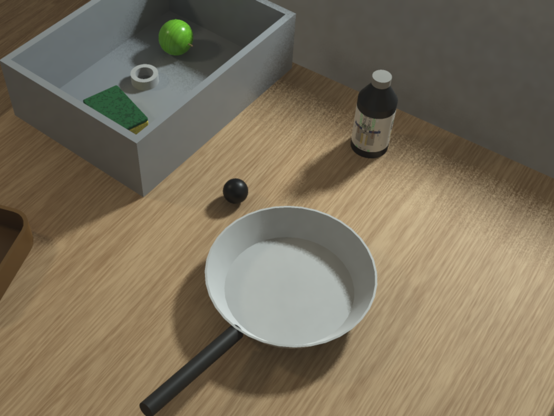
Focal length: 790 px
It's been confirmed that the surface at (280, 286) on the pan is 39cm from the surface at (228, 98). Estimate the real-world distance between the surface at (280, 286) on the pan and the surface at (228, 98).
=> 39cm
